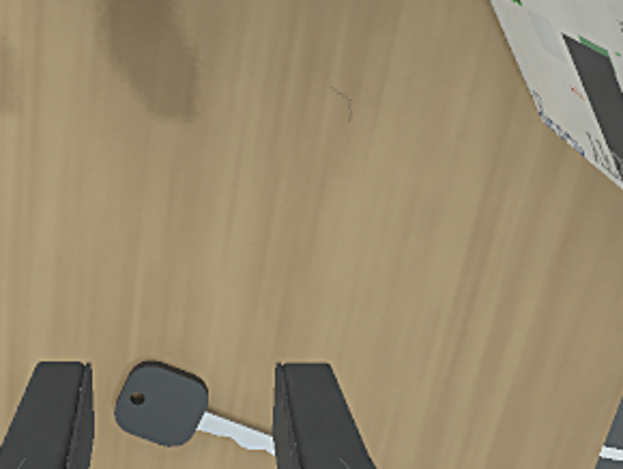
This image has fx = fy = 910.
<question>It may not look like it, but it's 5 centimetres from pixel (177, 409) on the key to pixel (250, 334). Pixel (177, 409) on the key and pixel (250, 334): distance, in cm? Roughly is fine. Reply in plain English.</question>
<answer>A straight line from pixel (177, 409) on the key to pixel (250, 334) would be 5 centimetres long.</answer>
